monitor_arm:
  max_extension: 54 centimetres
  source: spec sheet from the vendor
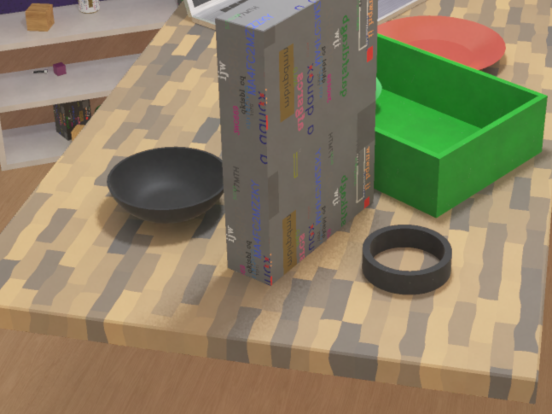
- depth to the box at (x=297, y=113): 115 centimetres
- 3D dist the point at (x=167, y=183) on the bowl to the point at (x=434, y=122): 35 centimetres
